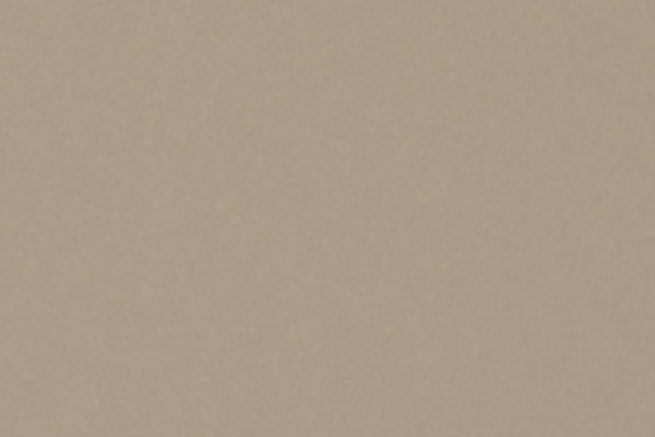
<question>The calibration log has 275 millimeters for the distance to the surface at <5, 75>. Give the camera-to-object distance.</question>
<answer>275 millimeters</answer>
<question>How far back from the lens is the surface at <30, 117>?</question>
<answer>271 millimeters</answer>
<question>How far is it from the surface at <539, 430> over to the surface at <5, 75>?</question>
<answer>94 millimeters</answer>
